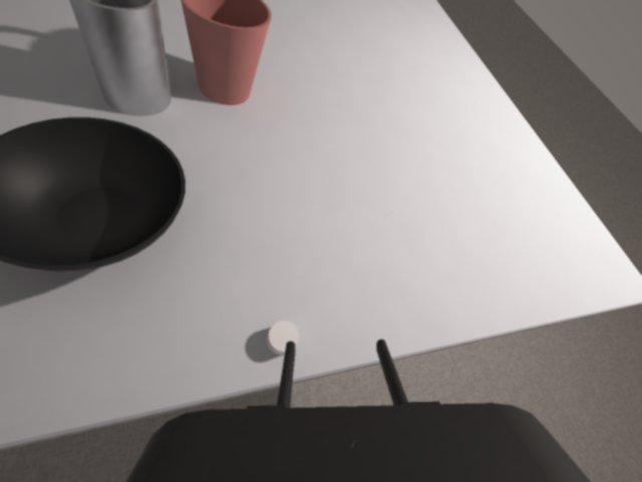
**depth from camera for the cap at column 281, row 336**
It's about 24.2 cm away.

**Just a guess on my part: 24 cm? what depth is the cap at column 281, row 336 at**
About 24.2 cm from the camera.

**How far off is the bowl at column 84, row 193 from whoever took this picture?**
The depth is 26.2 cm.

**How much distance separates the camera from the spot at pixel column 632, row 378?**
The depth is 148.2 cm.

